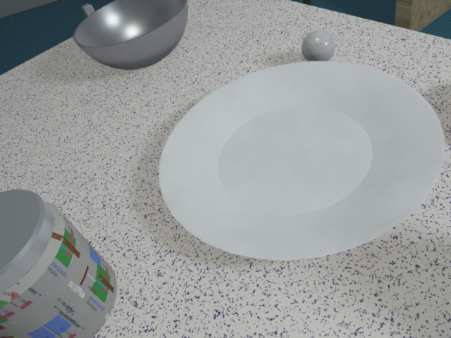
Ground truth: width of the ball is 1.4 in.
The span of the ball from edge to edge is 1.4 in.
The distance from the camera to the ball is 16.3 in.
